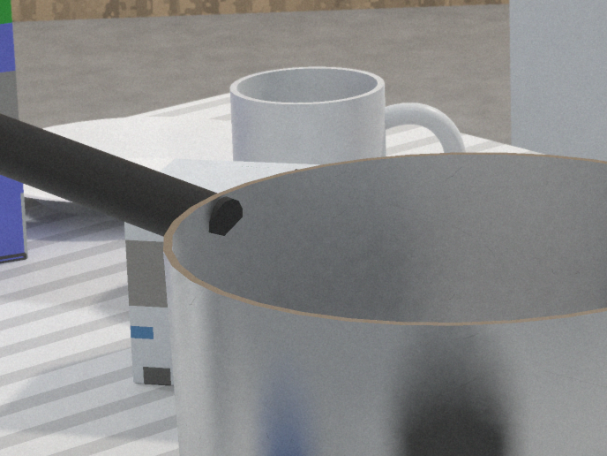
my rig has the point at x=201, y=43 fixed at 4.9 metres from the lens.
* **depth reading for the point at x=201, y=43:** 4.9 metres
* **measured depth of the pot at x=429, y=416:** 0.96 metres
